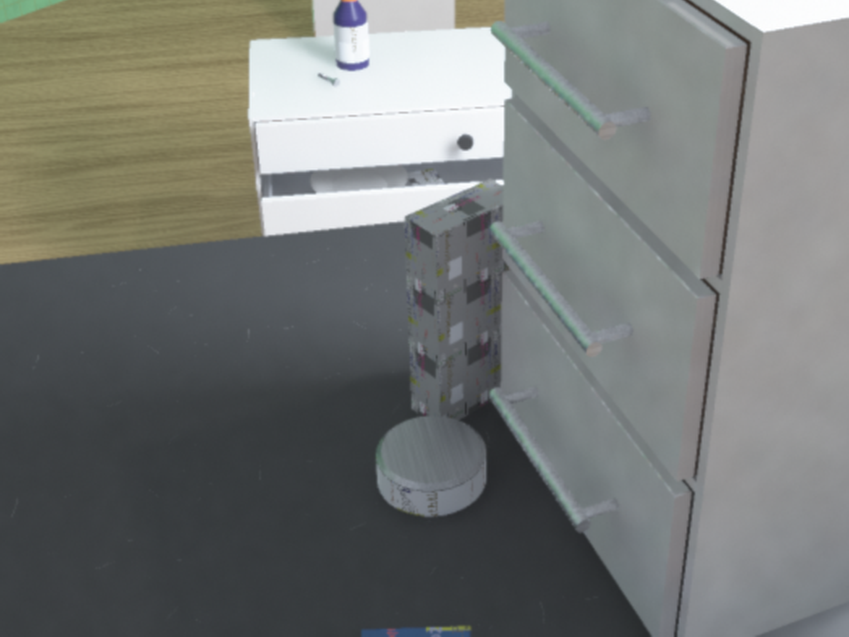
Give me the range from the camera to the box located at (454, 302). The z-distance from the camera to the box located at (454, 302) is 97.5 cm.
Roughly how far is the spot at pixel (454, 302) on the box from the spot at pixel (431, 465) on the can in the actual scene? From the spot at pixel (454, 302) on the box to the spot at pixel (431, 465) on the can it is 12.7 cm.
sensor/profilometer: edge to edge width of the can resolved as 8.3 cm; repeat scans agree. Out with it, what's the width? The can has a width of 8.3 cm.
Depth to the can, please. The can sits 95.1 cm from the camera.
